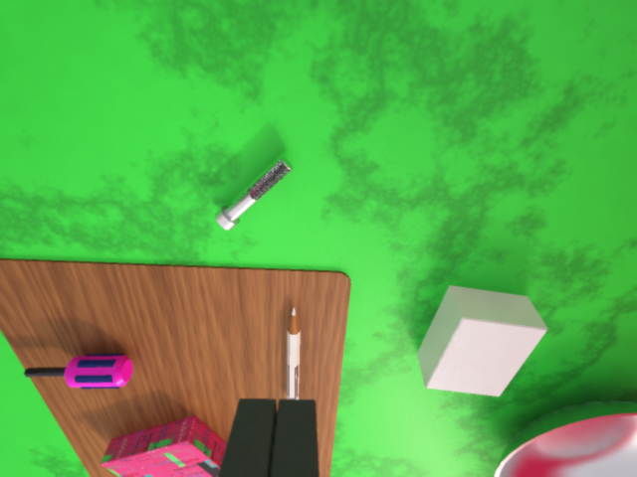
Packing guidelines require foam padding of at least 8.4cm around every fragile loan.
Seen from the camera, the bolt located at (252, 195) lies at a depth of 19.7cm.
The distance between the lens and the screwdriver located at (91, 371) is 26.3cm.
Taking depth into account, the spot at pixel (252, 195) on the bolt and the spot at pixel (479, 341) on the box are 15.6cm apart.
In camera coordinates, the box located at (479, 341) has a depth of 22.7cm.
